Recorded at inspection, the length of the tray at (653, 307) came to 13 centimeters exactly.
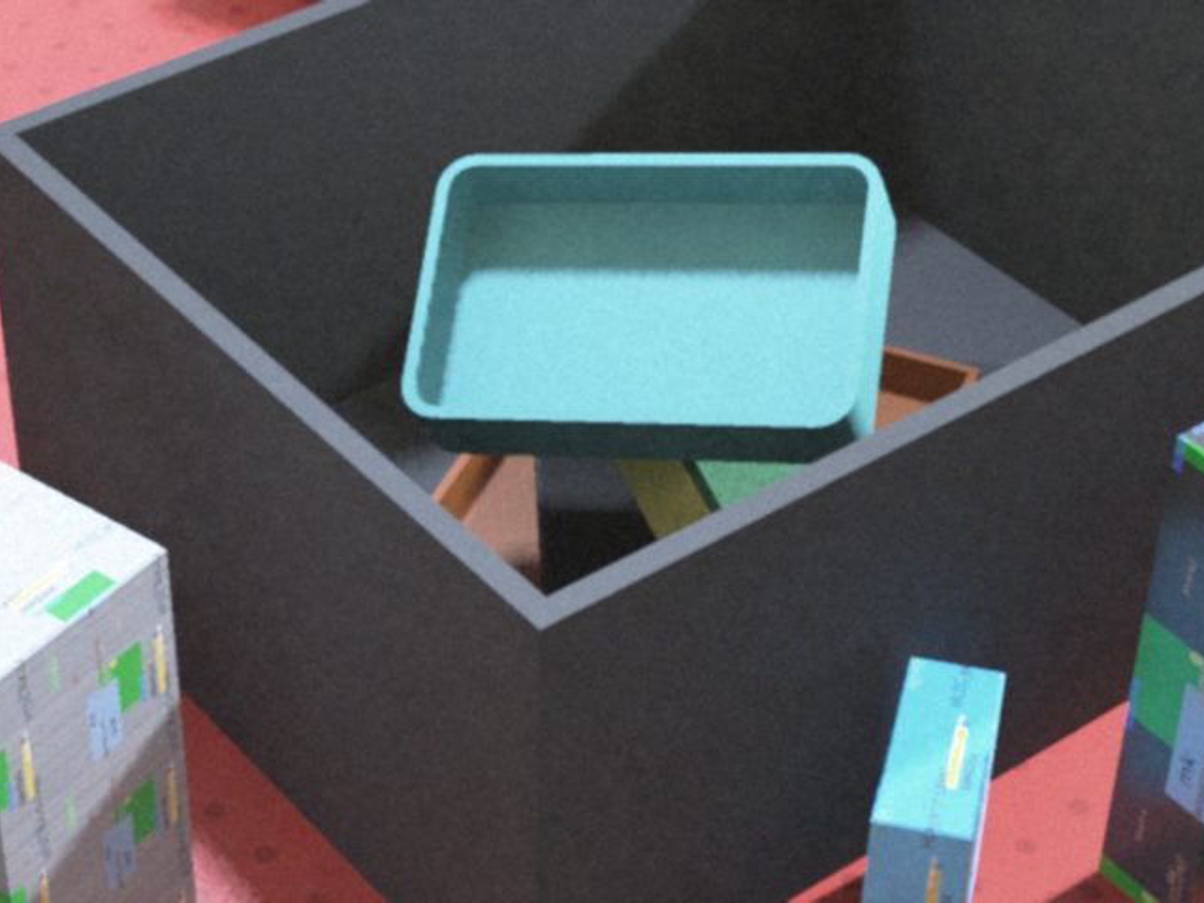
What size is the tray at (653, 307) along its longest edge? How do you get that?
Real size ≈ 13.0 cm (your figure)
No estimate is needed, so the answer is 13.0 cm.
